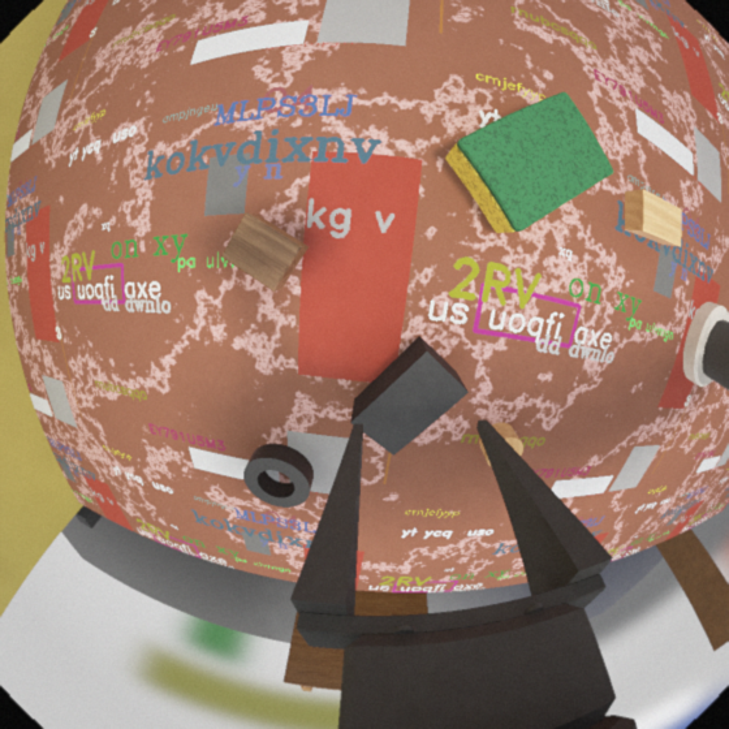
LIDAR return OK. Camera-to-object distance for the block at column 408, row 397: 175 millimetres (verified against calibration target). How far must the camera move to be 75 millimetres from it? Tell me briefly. It works out to 100 millimetres.
